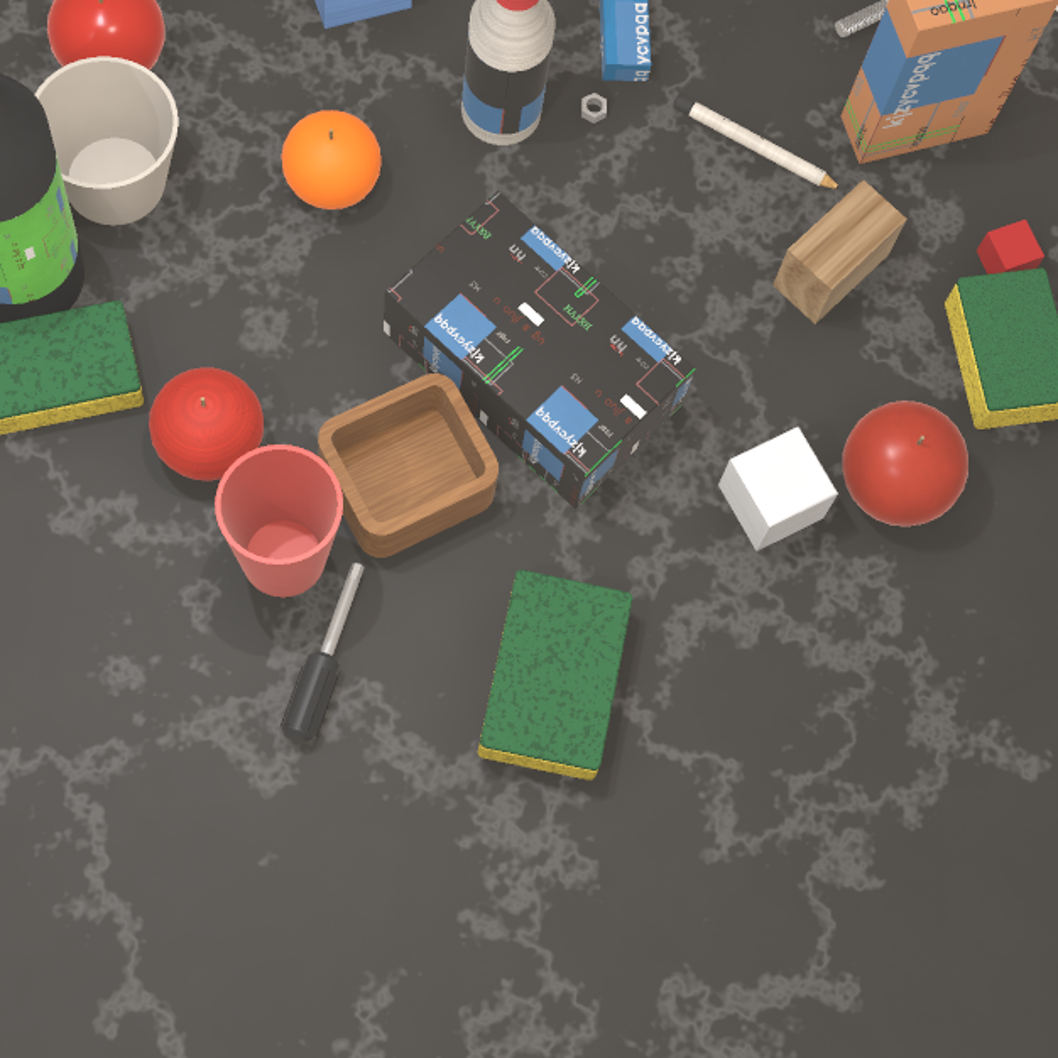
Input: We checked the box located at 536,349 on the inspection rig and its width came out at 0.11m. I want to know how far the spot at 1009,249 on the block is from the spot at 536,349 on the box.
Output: ~0.33m
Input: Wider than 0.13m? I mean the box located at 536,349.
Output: no
